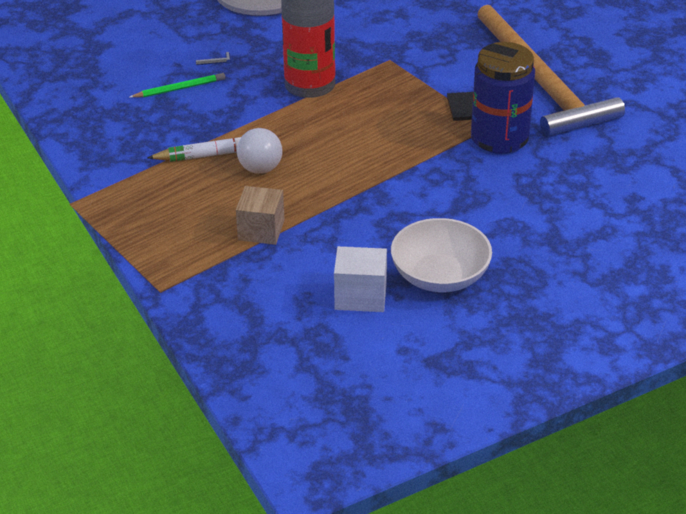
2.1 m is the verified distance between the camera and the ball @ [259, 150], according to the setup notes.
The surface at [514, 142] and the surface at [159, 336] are 0.63 m apart.
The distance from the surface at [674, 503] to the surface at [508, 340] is 0.93 m.
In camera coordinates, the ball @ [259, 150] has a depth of 2.1 m.
